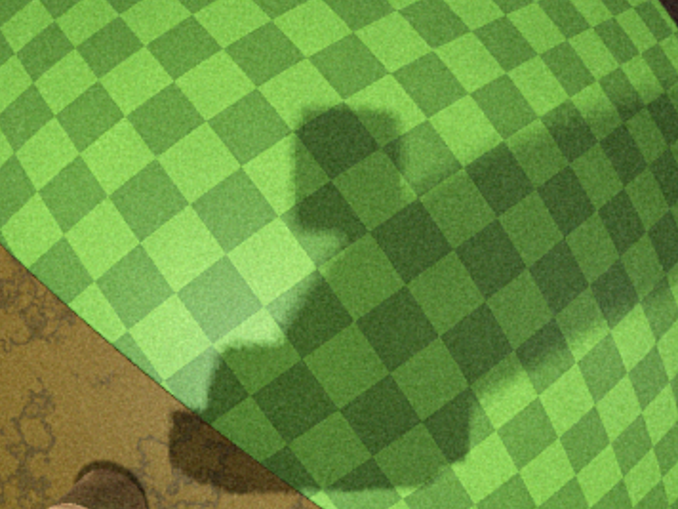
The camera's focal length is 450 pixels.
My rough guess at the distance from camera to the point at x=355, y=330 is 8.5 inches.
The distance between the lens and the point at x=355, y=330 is 6.8 inches.
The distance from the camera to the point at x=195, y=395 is 6.4 inches.
